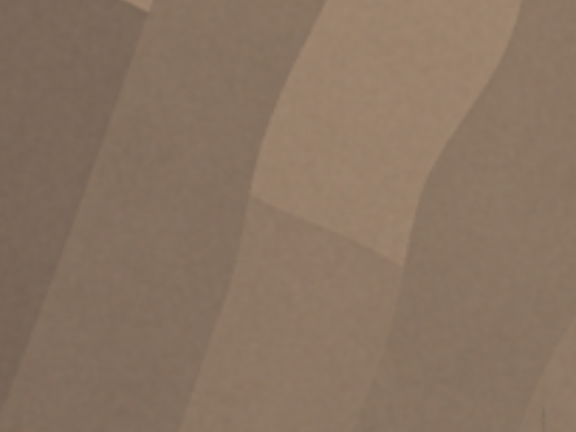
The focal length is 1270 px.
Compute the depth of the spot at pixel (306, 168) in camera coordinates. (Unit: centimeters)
32.3
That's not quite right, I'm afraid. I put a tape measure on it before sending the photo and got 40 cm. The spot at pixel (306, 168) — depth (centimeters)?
40
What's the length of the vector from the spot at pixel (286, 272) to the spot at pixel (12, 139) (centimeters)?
10
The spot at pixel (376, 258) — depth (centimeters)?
39.6
